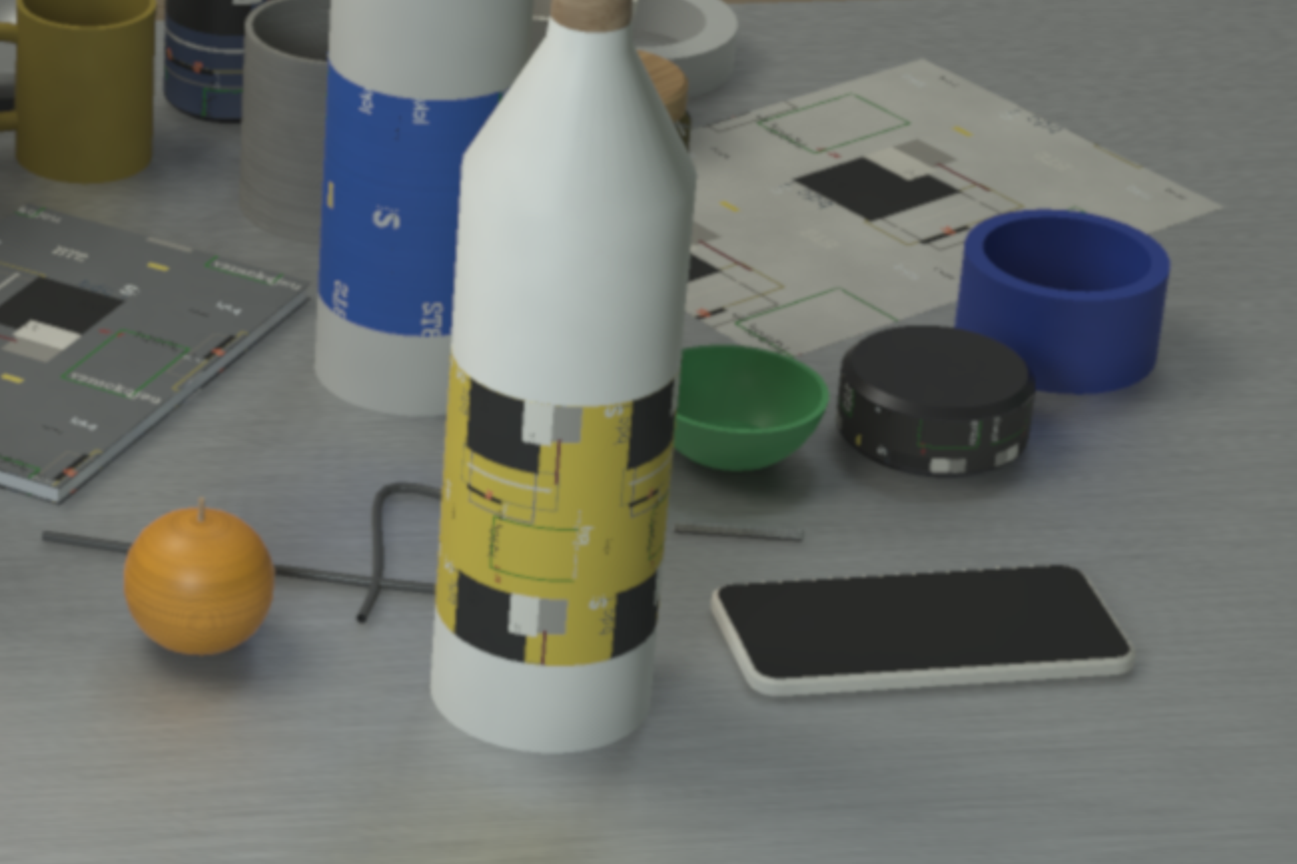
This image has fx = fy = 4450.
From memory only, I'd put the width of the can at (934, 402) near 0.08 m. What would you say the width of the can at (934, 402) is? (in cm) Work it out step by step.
Distance ≈ 194.5 cm
Endpoints: (837, 401), (1032, 401)
Size in the image = 1032 − 837 = 195 px
Actual size = distance × size in the image / focal length = 194.5 × 195 / 4450 = 8.5 cm
